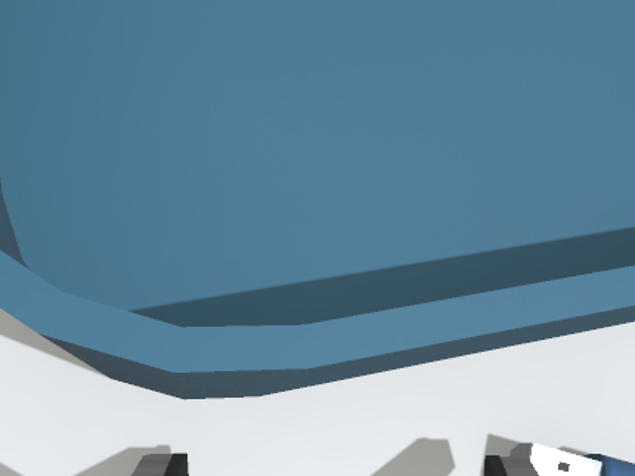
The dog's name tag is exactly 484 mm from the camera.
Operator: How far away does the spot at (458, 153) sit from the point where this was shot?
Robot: 123 mm
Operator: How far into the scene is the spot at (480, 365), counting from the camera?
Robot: 117 mm
